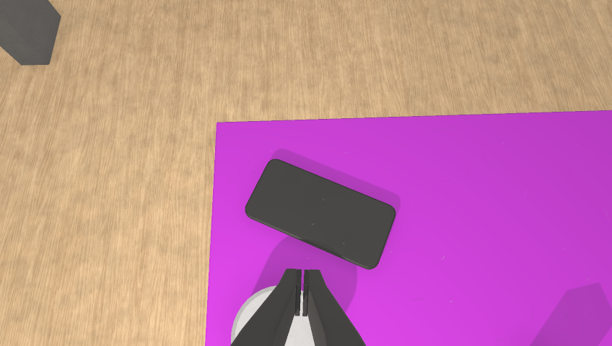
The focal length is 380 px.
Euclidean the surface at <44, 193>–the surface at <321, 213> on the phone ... 133.7 cm
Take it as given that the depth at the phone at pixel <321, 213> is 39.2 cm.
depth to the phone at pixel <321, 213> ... 39.2 cm
